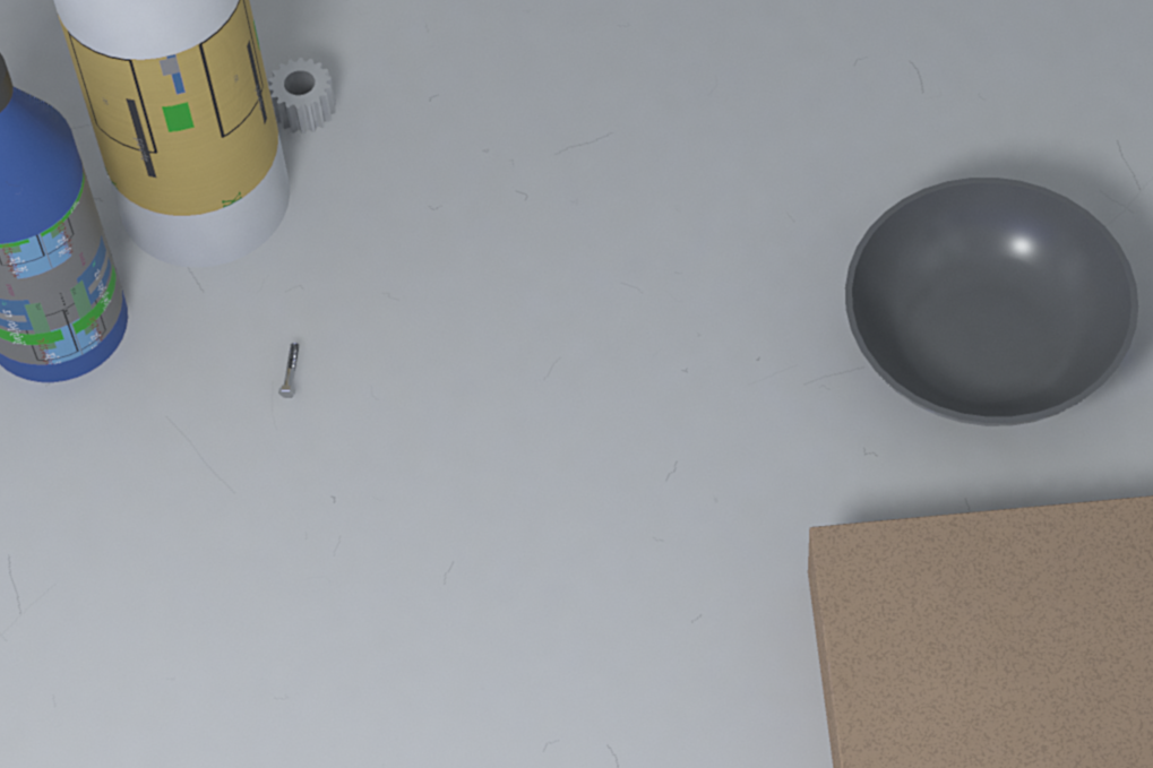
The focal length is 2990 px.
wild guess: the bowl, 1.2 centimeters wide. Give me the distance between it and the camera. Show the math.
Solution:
Physical span ≈ 12.4 cm
Edges: (845, 301), (1137, 301)
Span in the image = 1137 - 845 = 292 px
Depth = focal length * physical span / span in the image = 2990 * 12.4 / 292 = 127.0 cm
